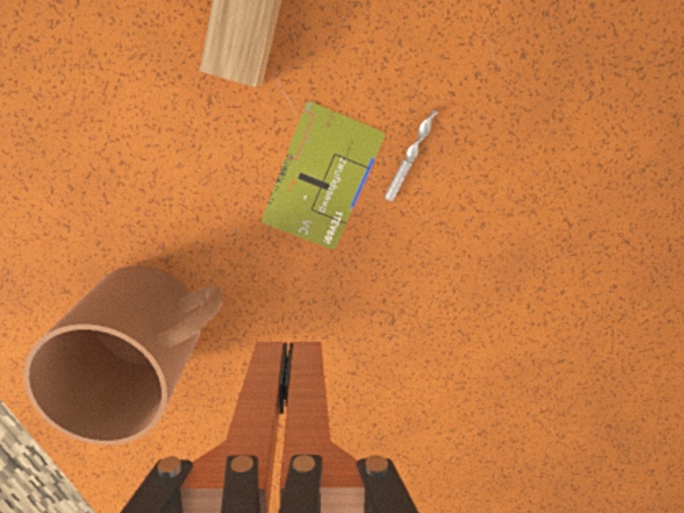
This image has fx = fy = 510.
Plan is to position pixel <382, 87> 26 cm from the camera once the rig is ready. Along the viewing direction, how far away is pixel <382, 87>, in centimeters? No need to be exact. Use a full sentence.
The distance between the lens and pixel <382, 87> is 31 cm.

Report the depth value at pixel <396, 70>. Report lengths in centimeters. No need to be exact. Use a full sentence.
Along the camera's viewing axis, pixel <396, 70> is 31 cm out.

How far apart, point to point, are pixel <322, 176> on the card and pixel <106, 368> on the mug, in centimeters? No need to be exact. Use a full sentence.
The 3D distance between pixel <322, 176> on the card and pixel <106, 368> on the mug comes to 21 cm.

